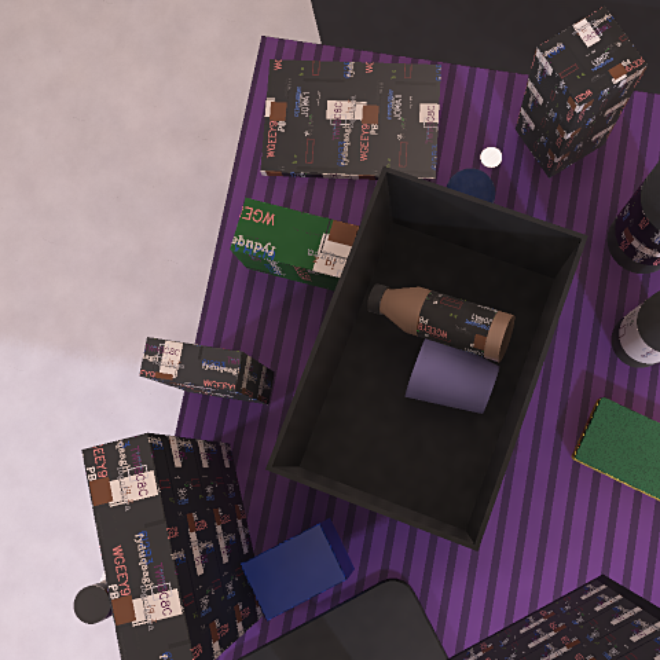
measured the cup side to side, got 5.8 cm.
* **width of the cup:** 5.8 cm
